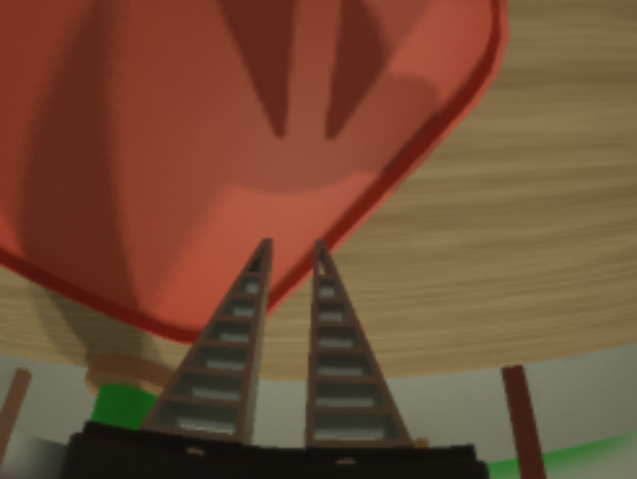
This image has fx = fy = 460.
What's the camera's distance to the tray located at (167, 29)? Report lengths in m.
approx. 0.136 m

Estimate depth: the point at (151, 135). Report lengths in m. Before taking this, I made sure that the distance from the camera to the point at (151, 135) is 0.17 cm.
That 0.17 cm doesn't fit this picture. I'd estimate 0.169 m.

